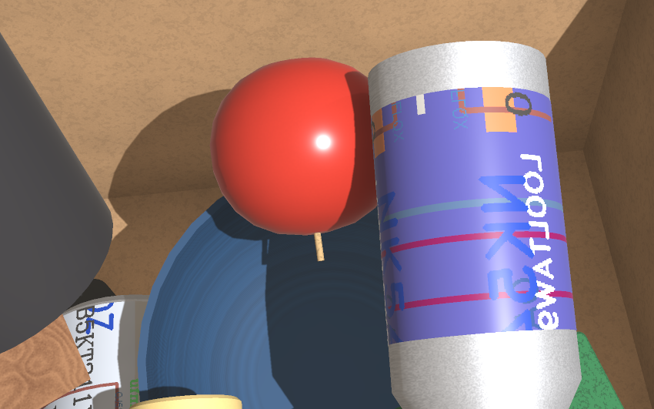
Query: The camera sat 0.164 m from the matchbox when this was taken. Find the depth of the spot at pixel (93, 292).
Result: 0.509 m
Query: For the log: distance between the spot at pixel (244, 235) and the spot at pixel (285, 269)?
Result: 0.026 m
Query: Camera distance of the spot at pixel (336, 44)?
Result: 0.452 m
